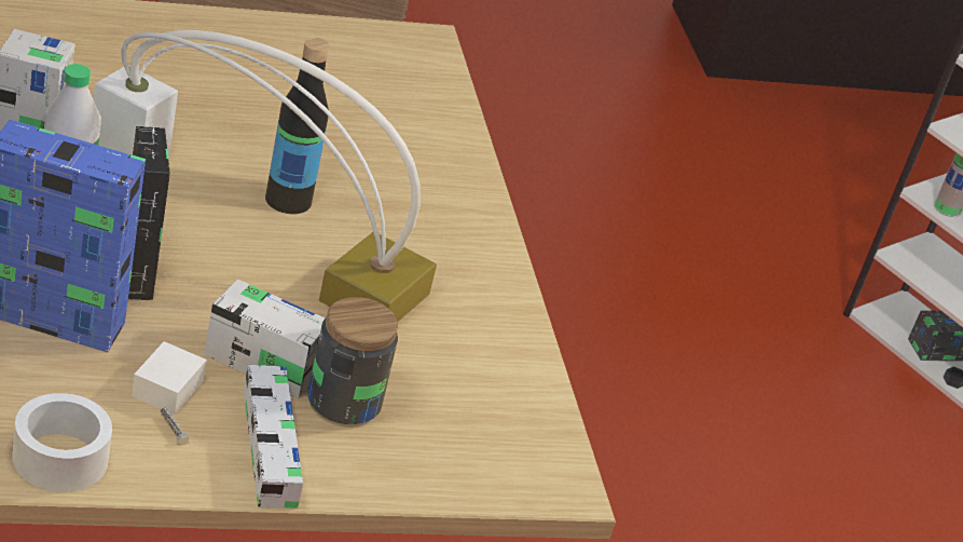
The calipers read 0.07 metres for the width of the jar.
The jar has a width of 0.07 metres.
